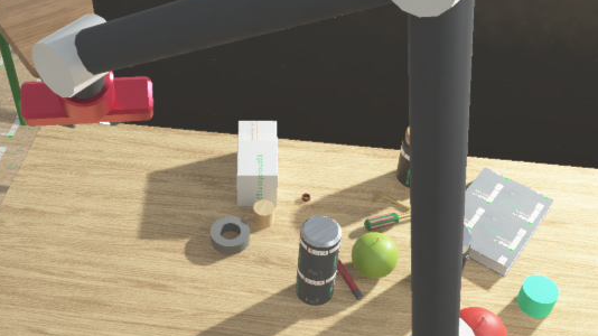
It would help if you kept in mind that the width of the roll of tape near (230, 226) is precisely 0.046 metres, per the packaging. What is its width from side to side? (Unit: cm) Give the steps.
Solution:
Actual size = 4.6 cm, as given
So the width is 4.6 cm.
